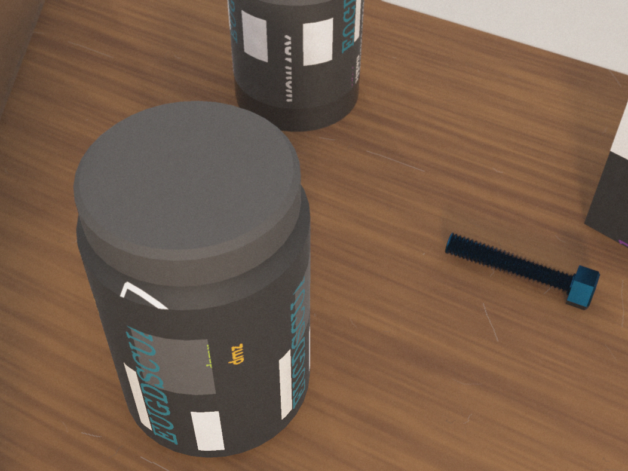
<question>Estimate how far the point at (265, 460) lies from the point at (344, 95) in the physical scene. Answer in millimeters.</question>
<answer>192</answer>
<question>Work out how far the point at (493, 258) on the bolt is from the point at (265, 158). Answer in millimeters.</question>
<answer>145</answer>
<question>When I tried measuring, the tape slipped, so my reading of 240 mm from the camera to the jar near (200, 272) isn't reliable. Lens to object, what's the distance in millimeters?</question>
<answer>228</answer>
